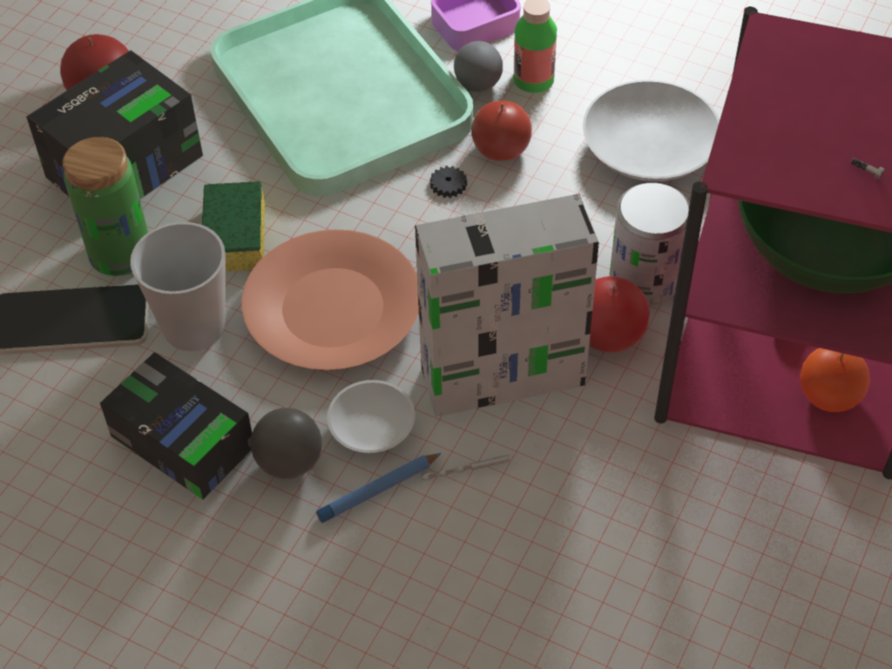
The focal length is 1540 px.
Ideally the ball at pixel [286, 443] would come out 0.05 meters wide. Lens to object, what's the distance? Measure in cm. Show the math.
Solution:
Actual size ≈ 6.5 cm
Endpoints: (251, 443), (321, 443)
Size in pixels = 321 - 251 = 70 px
Depth = focal length · actual size / size in pixels = 1540 · 6.5 / 70 = 143.0 cm
